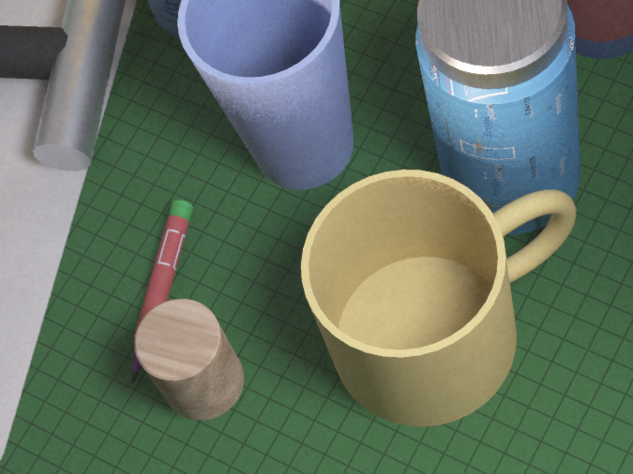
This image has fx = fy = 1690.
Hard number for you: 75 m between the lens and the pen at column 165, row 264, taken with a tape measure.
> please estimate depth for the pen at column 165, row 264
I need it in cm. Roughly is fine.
I think there's been a mix-up: it looks like 75 cm, not 75 m.
